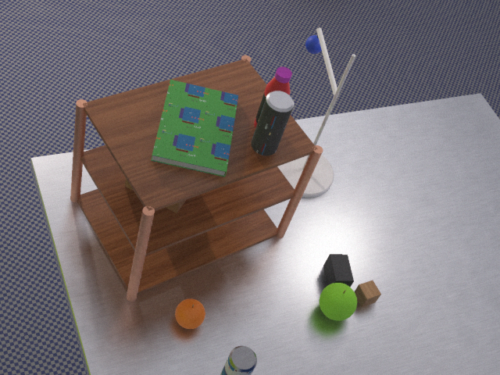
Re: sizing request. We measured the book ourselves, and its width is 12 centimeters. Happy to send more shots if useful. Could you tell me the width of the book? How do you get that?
True span: about 12.0 cm (given)
There's nothing to calculate: the width is 12.0 cm.
